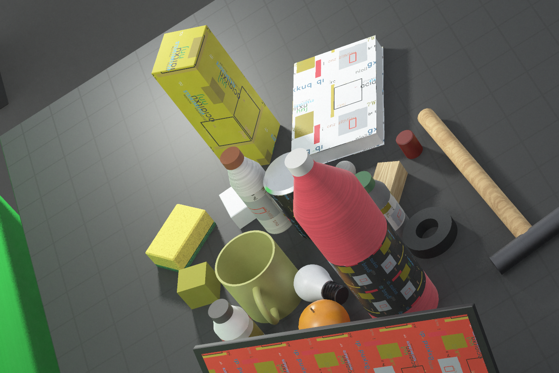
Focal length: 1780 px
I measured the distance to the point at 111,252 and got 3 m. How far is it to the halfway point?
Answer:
1.5 m
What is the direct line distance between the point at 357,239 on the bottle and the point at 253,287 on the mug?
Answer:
0.28 m
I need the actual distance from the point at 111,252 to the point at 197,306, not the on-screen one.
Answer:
0.25 m
